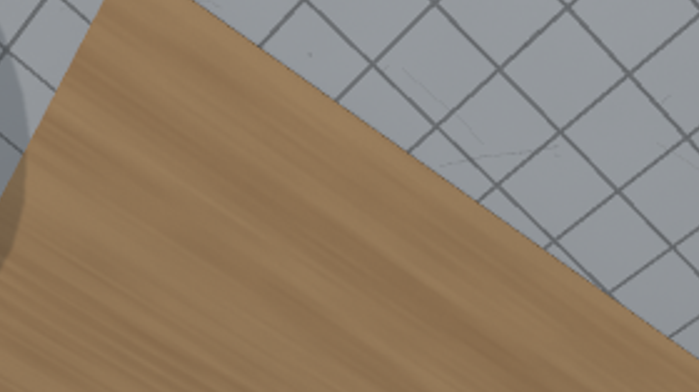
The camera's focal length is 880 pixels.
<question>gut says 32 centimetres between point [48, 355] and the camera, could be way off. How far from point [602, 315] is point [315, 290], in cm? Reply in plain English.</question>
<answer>Roughly 7.1 centimetres in a straight line.</answer>
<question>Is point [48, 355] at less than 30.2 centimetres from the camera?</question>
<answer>Yes</answer>
